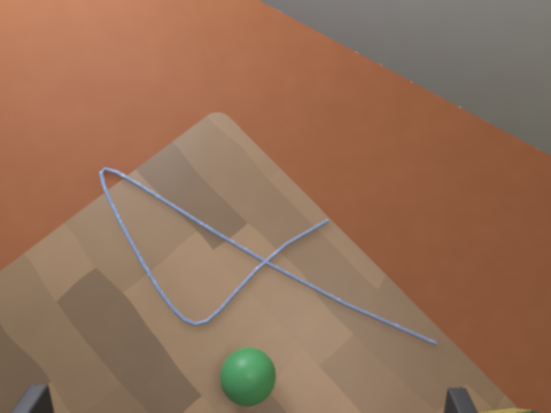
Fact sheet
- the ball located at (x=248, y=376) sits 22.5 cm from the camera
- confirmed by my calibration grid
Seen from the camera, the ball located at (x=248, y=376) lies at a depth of 22.5 cm.
